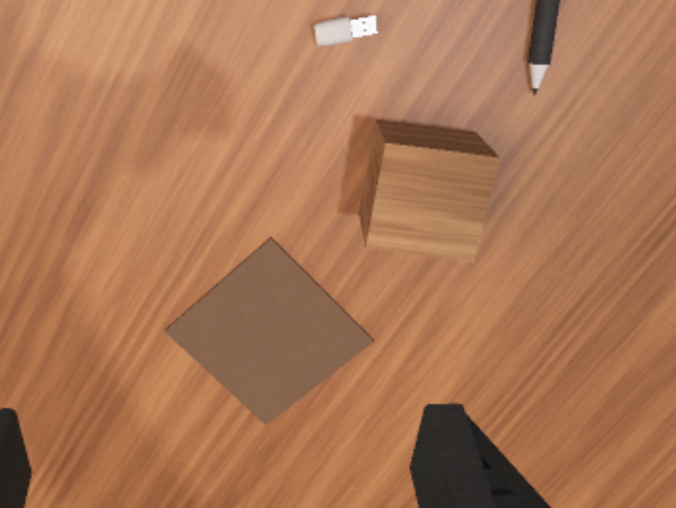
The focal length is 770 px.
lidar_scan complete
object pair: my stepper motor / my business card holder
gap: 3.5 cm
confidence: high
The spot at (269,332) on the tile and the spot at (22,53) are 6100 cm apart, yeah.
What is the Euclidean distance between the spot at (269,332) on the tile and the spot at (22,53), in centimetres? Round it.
Roughly 20 cm. The 6100 cm figure must have the wrong number or unit.

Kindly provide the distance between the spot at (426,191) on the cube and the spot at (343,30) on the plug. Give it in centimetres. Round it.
about 9 cm

